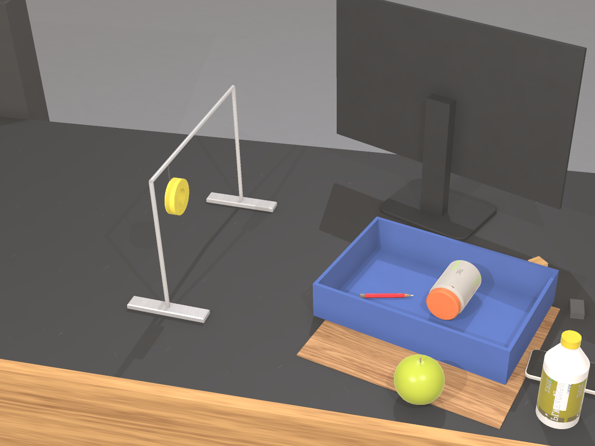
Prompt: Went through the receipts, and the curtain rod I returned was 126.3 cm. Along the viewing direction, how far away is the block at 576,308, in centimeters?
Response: Approx. 169 cm.

